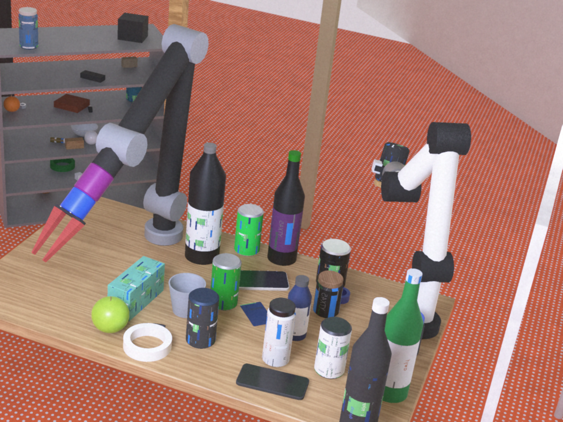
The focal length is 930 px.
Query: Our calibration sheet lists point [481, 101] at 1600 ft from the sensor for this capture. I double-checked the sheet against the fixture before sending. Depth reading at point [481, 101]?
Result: That 1600 ft doesn't fit this picture. I'd estimate 18.3 ft.
